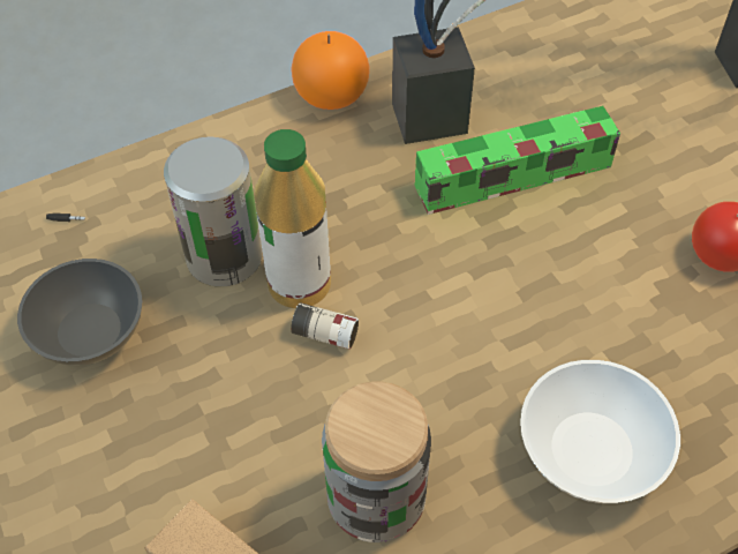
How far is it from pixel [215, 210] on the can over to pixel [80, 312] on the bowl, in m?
0.162
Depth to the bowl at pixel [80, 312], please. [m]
0.857
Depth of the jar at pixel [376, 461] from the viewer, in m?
0.653
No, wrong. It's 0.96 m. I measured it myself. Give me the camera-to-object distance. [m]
0.96
